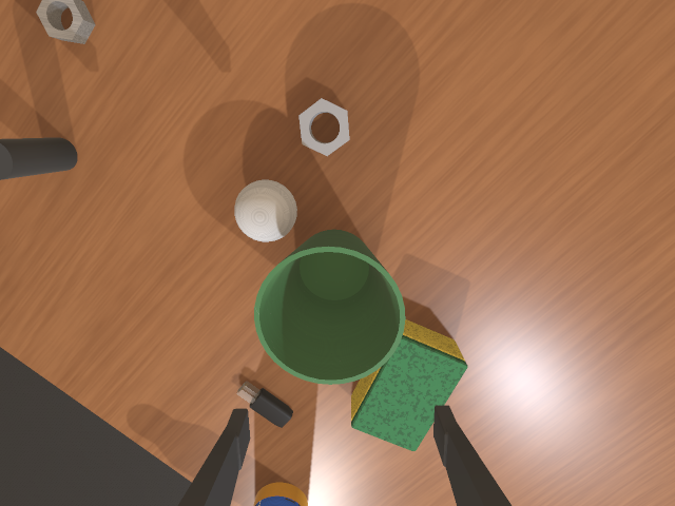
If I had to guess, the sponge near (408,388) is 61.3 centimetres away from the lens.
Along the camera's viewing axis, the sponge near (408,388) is 30.1 centimetres out.
